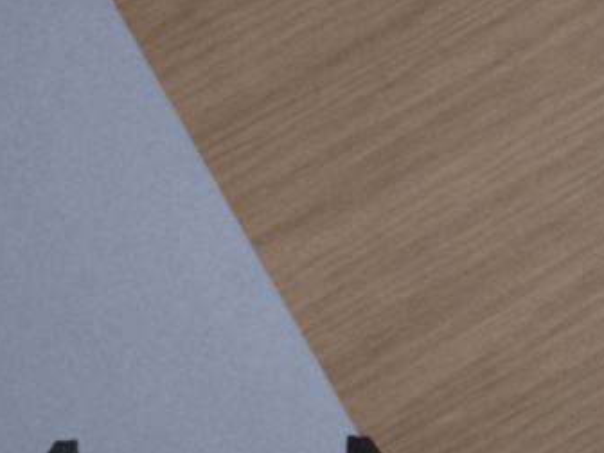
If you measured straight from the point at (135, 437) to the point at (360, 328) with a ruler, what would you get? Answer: 9.9cm
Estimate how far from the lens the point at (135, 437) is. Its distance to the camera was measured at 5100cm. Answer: That 5100cm doesn't fit this picture. I'd estimate 26.5cm.
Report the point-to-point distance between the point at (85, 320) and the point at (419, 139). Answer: 15.2cm
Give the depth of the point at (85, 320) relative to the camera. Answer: 26.2cm
